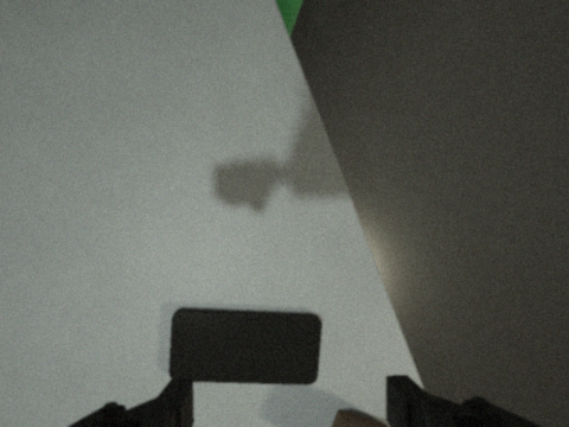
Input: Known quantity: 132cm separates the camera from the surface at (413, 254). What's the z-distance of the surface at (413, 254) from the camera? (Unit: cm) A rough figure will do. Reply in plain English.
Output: The surface at (413, 254) has a depth from the camera of 132cm.
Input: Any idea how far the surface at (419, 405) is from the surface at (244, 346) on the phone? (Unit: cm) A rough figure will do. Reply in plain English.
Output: Measured in 3D, the distance from the surface at (244, 346) on the phone to the surface at (419, 405) is 27cm.
